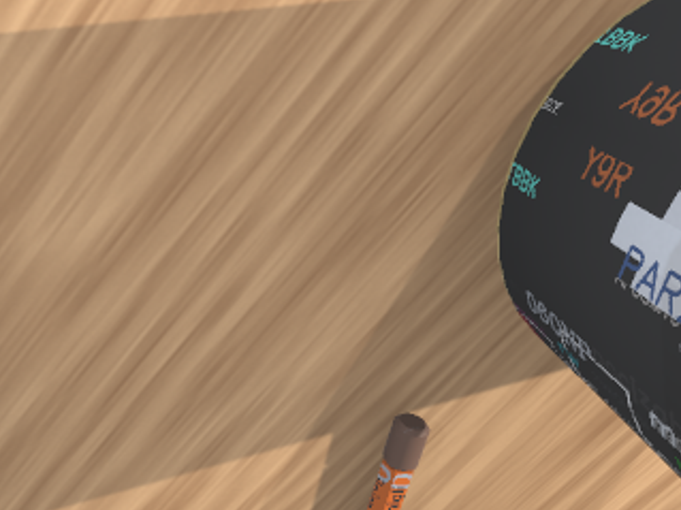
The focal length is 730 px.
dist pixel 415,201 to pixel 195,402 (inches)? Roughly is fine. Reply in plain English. Roughly 2 inches in a straight line.
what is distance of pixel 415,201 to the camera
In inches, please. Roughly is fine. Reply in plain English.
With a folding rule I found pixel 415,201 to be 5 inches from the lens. I'll go with the given 5 inches.
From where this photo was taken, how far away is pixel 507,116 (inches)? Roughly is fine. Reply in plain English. It's 5 inches away.
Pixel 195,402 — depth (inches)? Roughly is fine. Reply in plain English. The depth is 5 inches.
